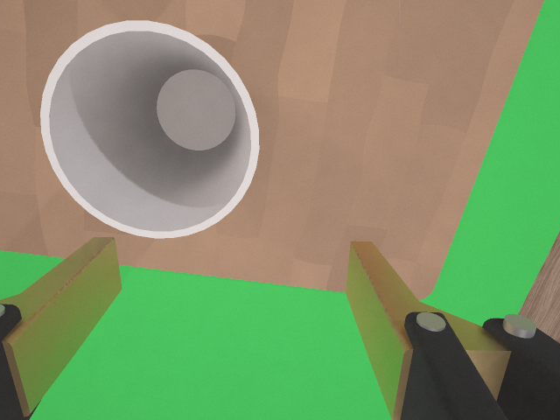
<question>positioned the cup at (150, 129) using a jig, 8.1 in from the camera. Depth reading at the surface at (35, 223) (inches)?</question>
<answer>Roughly 9.6 in.</answer>
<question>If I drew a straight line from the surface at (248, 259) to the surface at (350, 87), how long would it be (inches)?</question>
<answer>Roughly 5.4 in.</answer>
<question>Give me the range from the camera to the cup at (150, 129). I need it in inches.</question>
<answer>8.1 in.</answer>
